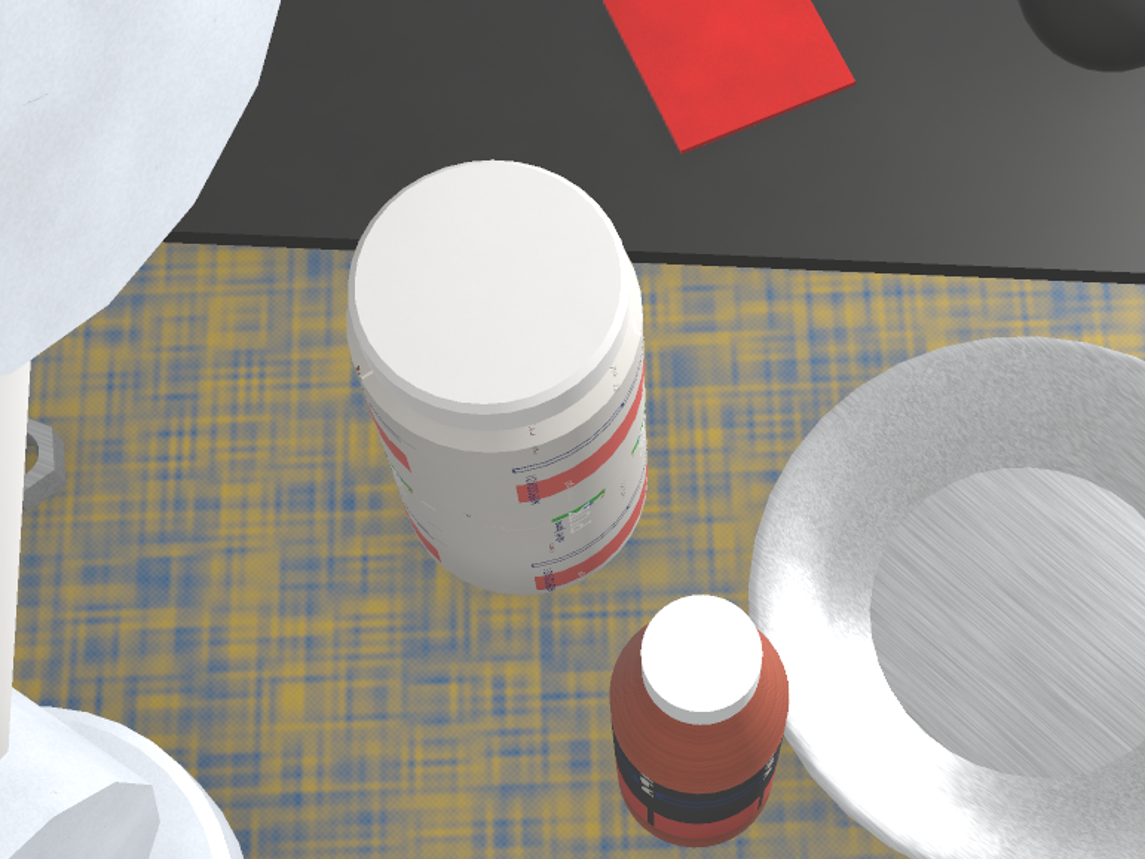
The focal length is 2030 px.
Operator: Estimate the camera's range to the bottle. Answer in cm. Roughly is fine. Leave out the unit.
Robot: 51
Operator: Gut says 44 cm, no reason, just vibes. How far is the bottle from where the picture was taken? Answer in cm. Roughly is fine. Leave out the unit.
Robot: 51
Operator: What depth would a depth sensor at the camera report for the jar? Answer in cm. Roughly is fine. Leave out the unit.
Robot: 51
